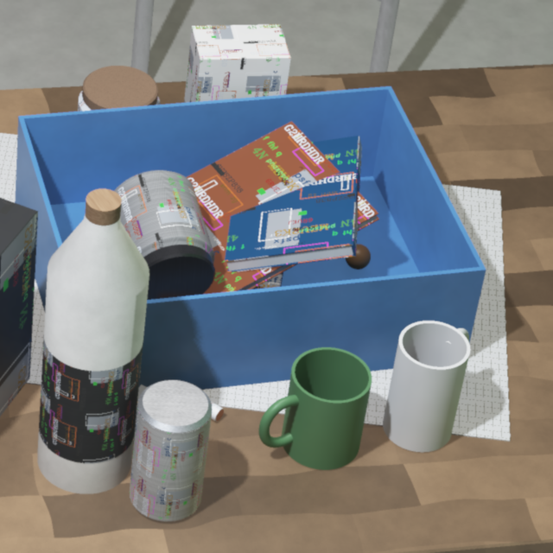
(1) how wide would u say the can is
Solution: 0.2 feet
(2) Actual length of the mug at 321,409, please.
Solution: 0.4 feet
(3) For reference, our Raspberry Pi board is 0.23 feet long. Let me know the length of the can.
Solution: 0.4 feet
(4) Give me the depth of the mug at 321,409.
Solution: 6.6 feet
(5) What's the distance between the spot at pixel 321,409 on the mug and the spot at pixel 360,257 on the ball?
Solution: 1 foot
